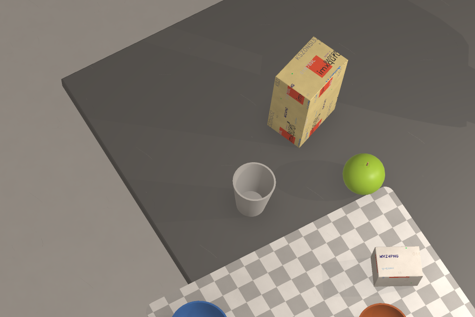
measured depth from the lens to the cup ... 1.87 metres
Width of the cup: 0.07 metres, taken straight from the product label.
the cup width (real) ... 0.07 metres
